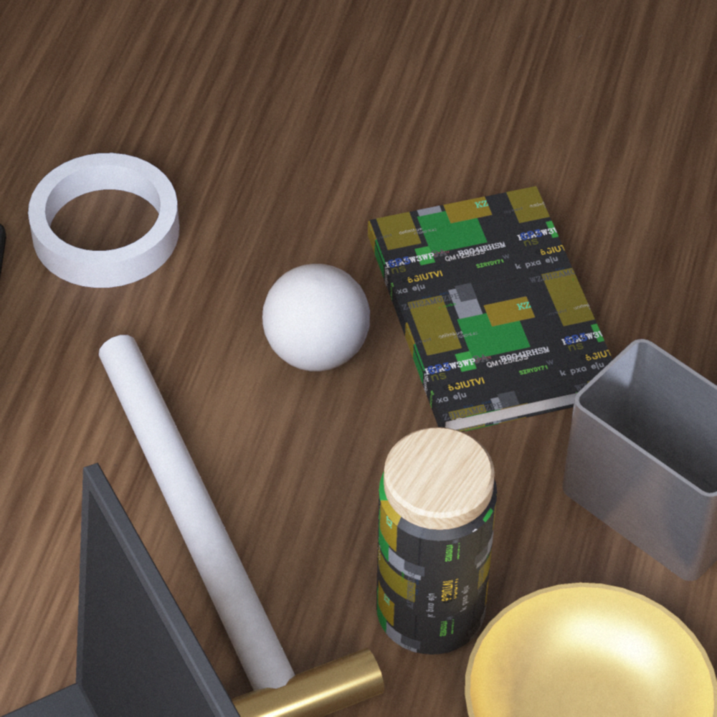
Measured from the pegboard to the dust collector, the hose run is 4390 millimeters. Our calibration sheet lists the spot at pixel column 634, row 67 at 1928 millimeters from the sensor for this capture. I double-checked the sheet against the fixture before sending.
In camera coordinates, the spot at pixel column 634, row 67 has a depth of 1928 millimeters.
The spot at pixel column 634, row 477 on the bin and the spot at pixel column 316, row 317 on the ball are 278 millimeters apart.
